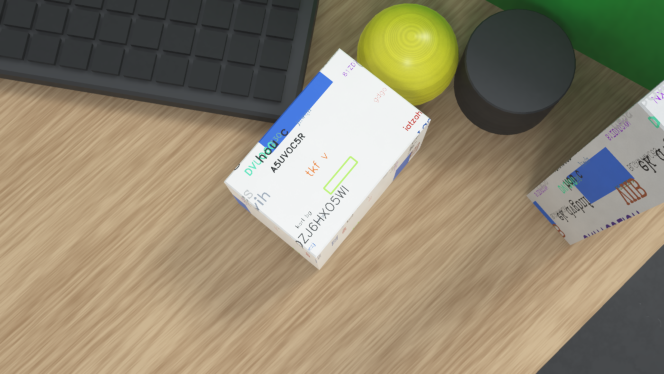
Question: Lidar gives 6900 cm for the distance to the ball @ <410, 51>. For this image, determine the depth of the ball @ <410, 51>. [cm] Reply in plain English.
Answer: 6900 cm can't be right. It looks like about 42.5 cm.

